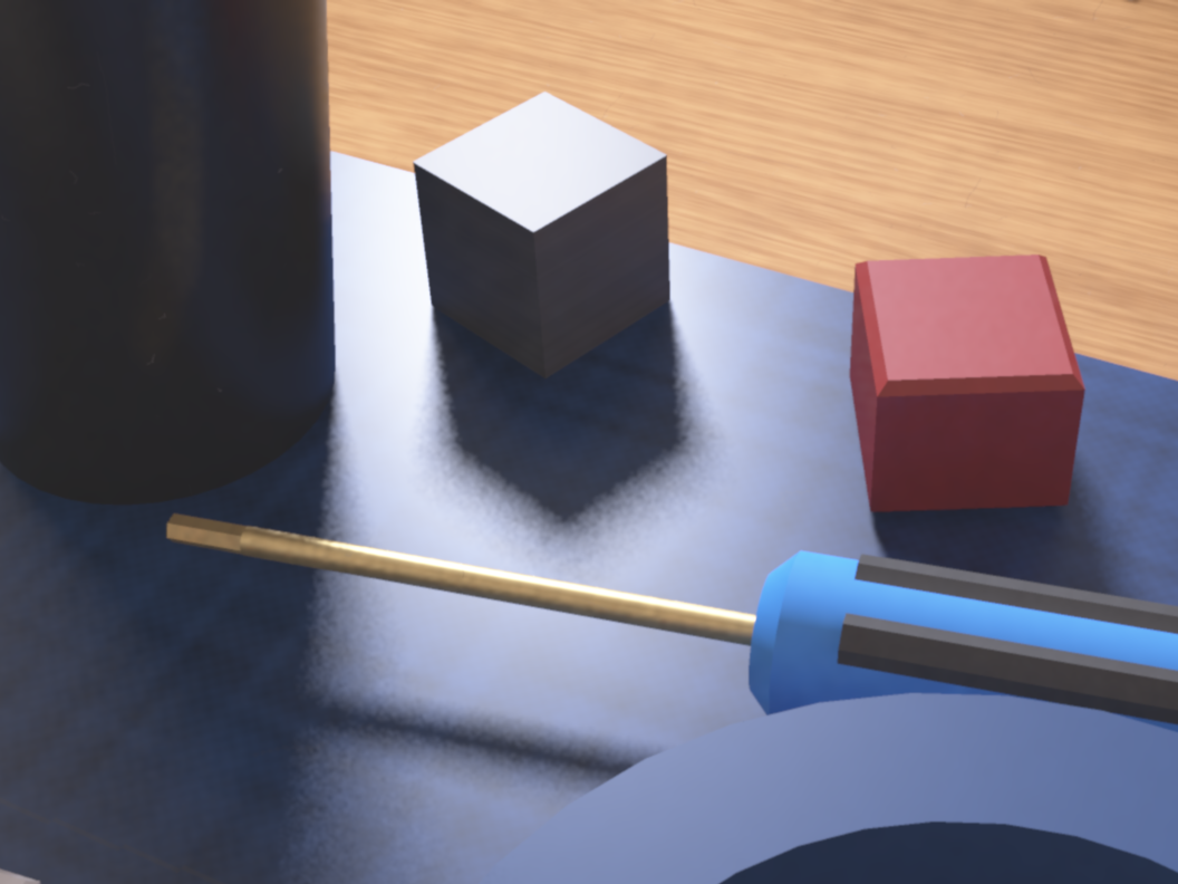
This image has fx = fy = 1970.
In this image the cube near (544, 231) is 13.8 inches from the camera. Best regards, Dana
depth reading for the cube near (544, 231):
13.8 inches
